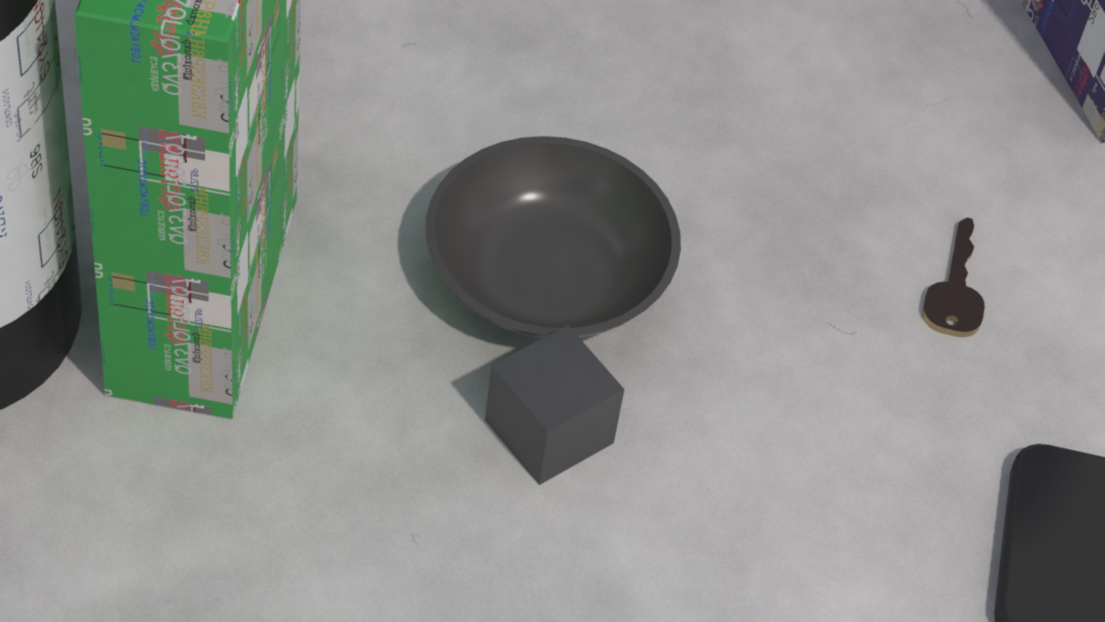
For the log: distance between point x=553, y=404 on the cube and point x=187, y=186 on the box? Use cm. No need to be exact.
14
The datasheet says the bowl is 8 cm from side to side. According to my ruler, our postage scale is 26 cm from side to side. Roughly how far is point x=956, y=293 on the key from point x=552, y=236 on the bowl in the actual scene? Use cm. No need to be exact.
13
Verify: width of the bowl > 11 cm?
no
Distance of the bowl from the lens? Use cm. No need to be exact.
82
